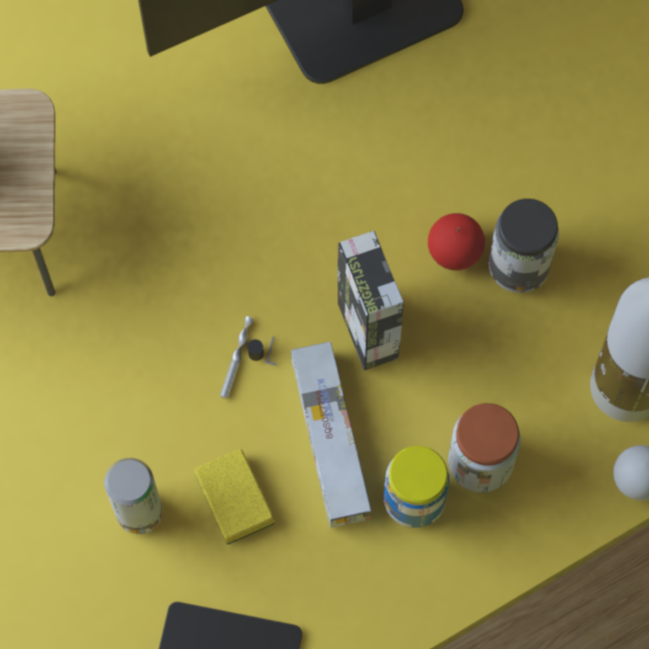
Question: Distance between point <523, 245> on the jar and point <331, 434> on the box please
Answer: Approx. 0.3 m.

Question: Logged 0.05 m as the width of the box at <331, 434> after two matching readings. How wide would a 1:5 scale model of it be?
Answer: 0.01 m.

